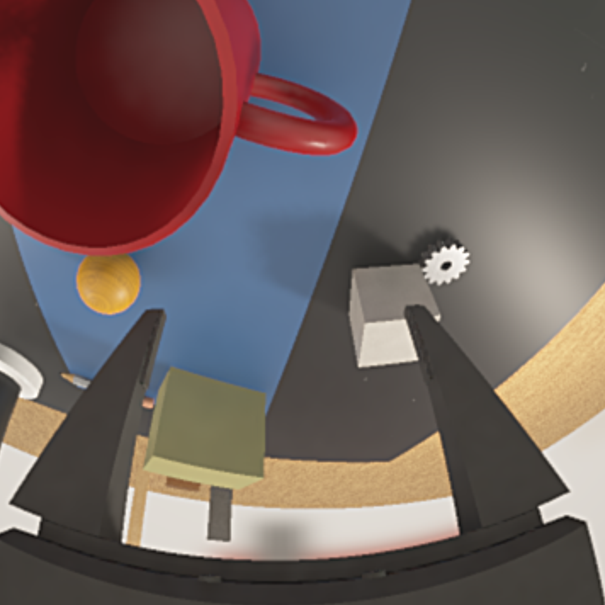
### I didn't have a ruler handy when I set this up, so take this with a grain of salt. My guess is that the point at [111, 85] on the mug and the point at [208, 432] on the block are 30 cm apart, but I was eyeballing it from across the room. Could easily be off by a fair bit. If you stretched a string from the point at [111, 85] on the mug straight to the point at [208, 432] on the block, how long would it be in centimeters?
about 25.4 cm

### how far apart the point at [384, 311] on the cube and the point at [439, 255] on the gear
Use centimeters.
about 5.1 cm

